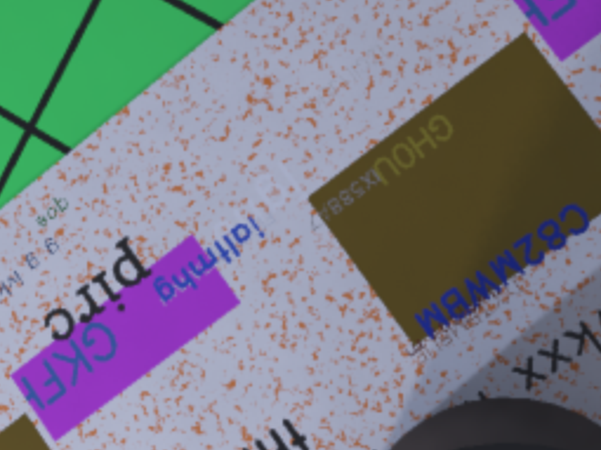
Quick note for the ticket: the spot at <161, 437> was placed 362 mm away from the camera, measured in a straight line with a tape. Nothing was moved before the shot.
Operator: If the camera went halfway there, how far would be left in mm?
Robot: 181 mm
